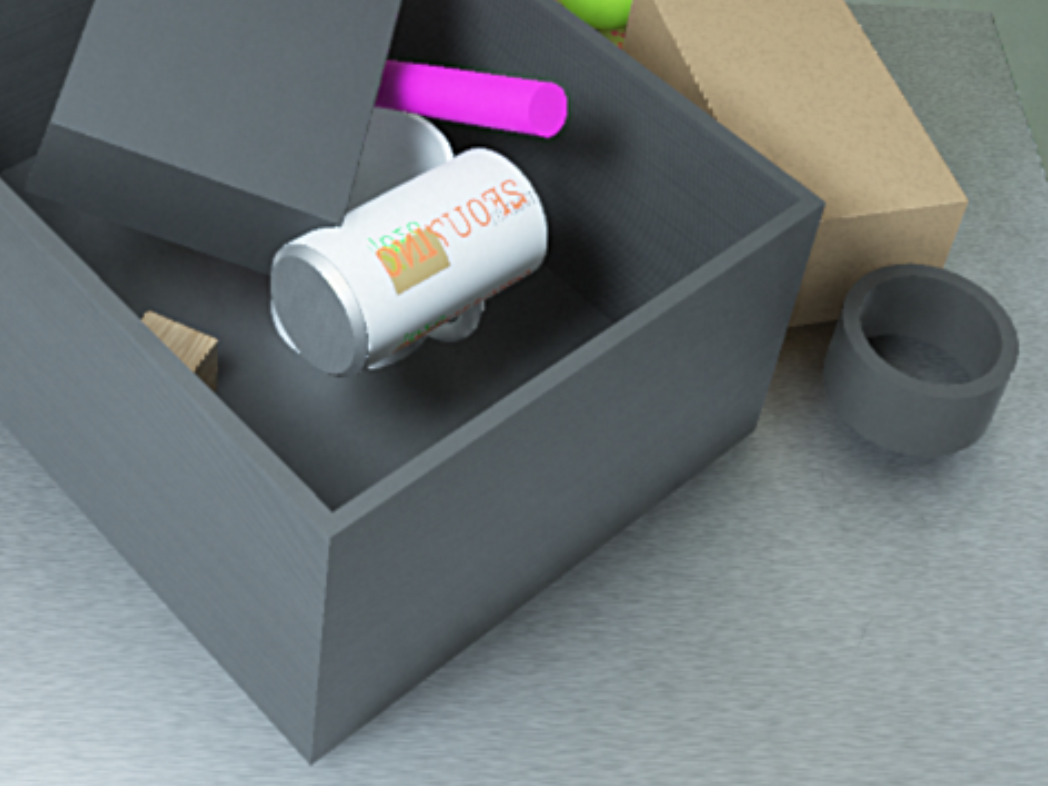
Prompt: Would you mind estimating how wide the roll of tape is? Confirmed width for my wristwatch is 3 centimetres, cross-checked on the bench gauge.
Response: Approximately 9 centimetres.

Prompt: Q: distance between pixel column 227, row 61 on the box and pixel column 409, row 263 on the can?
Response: Approximately 12.5 centimetres.

